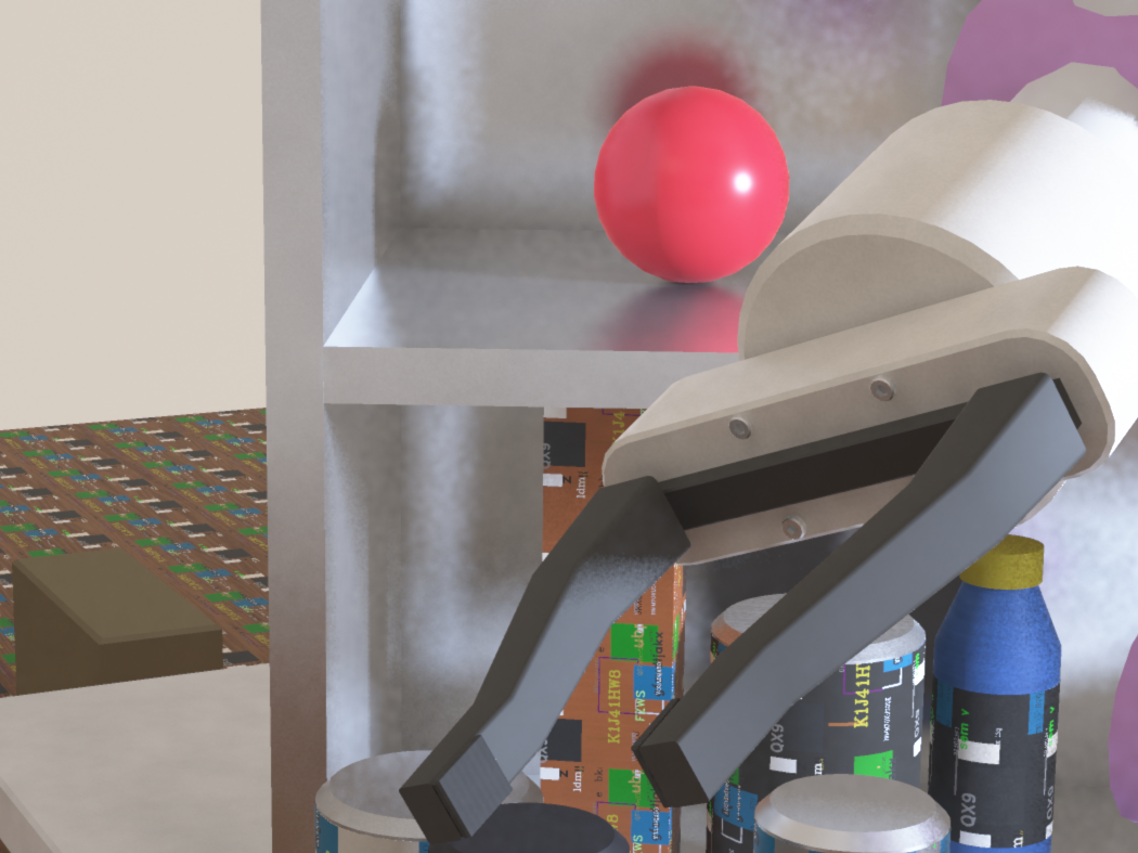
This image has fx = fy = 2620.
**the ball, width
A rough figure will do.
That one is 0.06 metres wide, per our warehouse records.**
0.06 metres

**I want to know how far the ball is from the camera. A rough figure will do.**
0.8 metres

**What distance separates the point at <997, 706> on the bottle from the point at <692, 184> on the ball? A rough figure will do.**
0.21 metres

